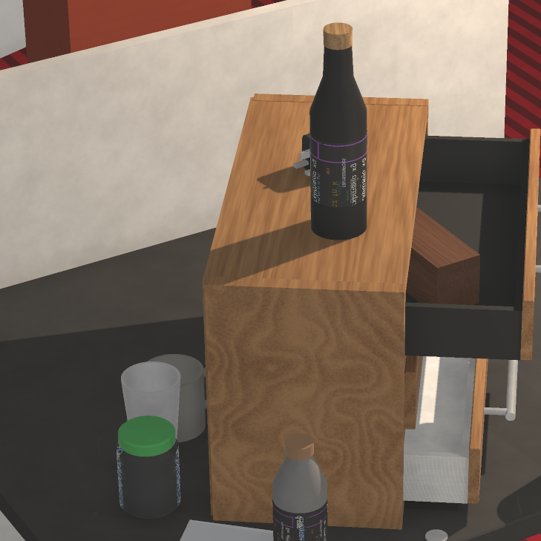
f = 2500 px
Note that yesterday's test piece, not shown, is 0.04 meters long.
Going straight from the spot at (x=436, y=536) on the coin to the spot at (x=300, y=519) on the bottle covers 0.2 meters.
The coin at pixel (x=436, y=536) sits 2.68 meters from the camera.
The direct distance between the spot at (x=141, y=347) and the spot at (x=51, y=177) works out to 0.26 meters.
